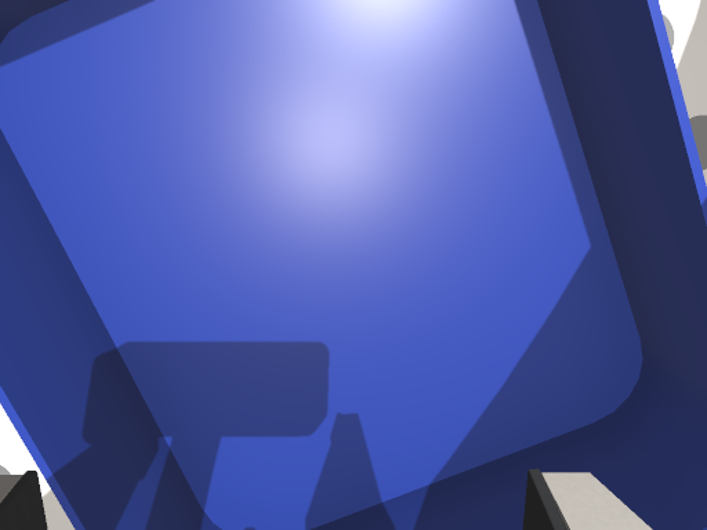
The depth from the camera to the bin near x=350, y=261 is 29 centimeters.
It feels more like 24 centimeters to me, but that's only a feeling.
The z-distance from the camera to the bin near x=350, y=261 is 29 centimeters.
